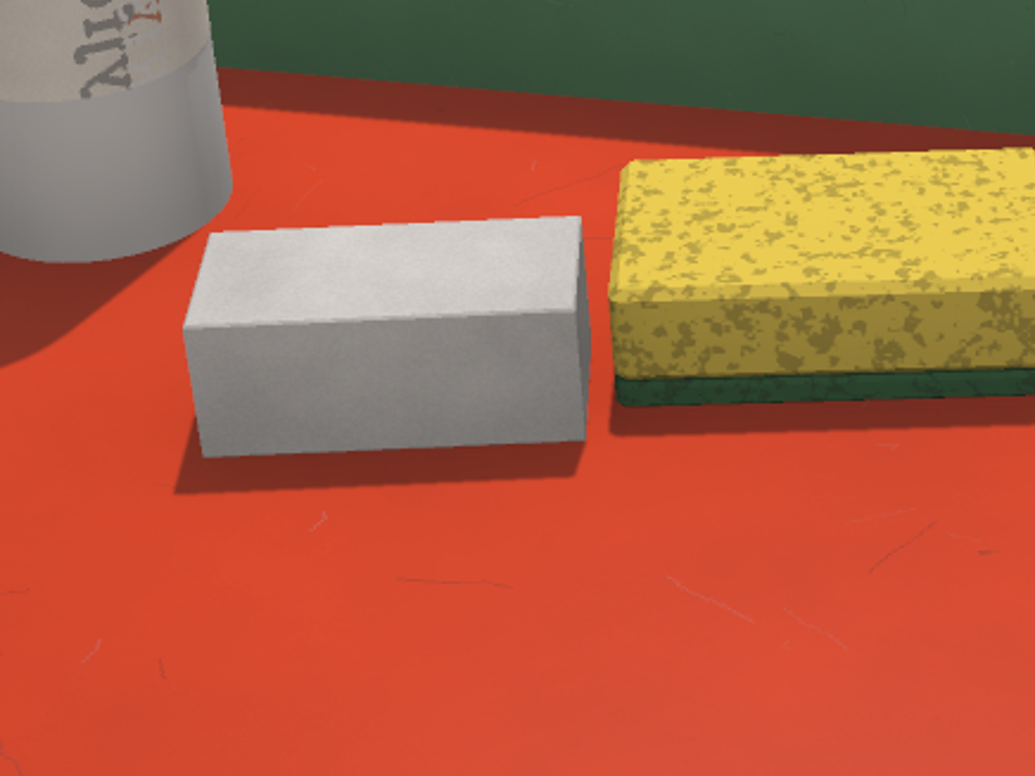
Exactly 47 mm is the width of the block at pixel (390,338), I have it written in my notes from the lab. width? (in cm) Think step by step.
Real span = 4.7 cm (from the question)
No estimate is needed, so the answer is 4.7 cm.
